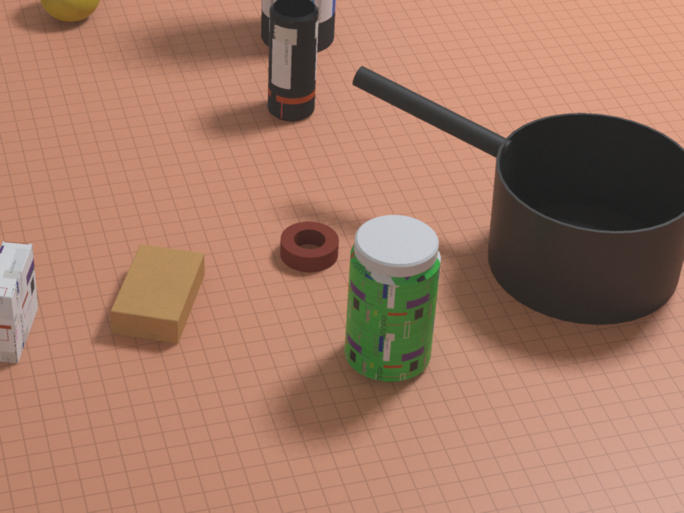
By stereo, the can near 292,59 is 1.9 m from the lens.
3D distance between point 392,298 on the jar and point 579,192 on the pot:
0.38 m
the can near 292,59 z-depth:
1.9 m
